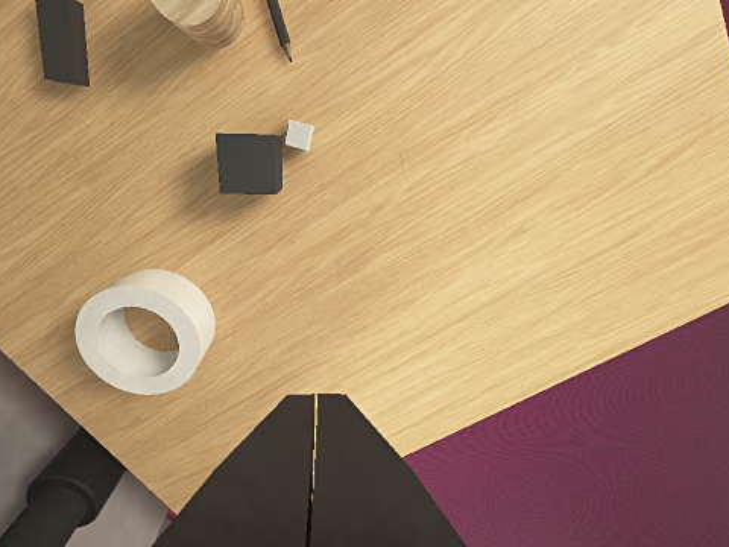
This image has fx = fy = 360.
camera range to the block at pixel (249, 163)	274 millimeters
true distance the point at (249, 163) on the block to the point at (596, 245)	340 millimeters
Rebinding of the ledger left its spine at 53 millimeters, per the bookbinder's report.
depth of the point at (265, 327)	372 millimeters
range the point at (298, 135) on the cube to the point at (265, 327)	197 millimeters
